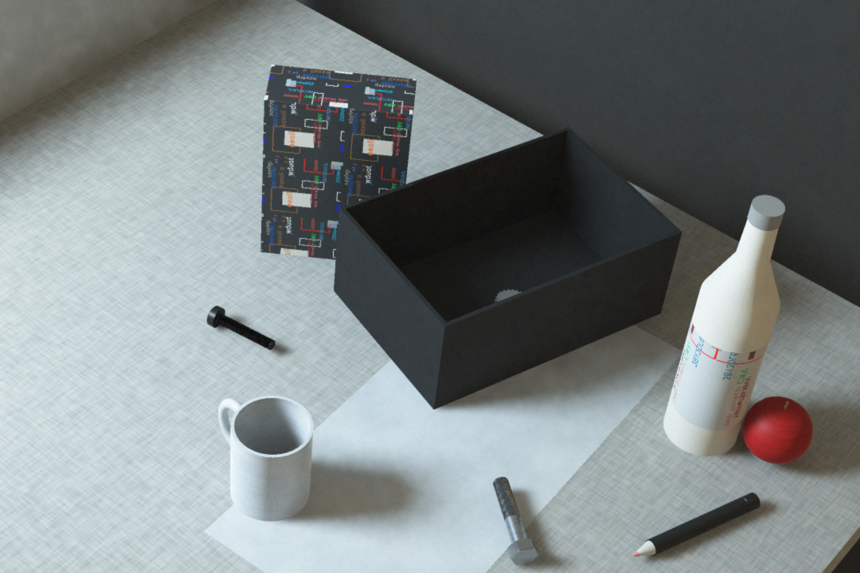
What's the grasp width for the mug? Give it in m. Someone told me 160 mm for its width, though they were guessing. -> 0.07 m
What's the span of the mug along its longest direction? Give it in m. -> 0.12 m
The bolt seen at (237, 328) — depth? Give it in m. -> 1.72 m
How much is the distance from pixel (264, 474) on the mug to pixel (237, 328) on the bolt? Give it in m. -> 0.25 m
